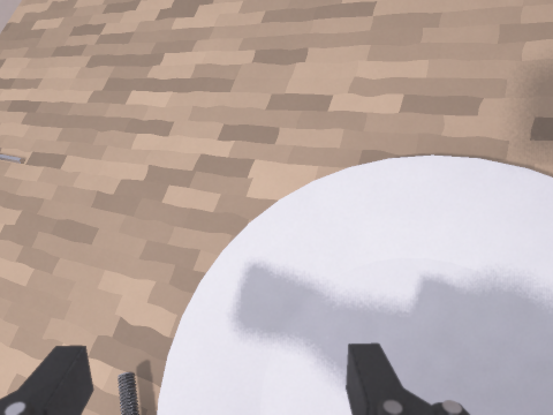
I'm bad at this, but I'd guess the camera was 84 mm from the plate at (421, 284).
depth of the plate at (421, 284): 219 mm
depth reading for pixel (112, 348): 269 mm
